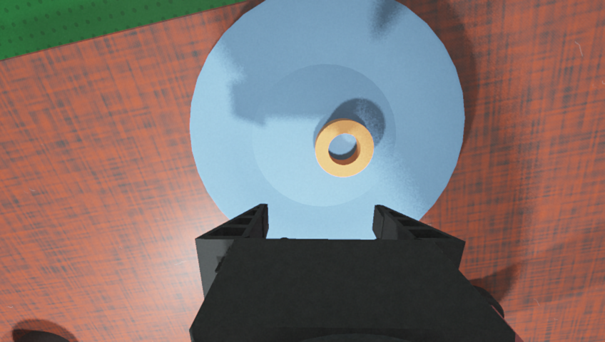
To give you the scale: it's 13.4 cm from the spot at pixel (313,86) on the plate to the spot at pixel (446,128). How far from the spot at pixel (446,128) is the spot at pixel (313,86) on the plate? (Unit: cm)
13.4

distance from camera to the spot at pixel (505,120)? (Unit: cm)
23.6

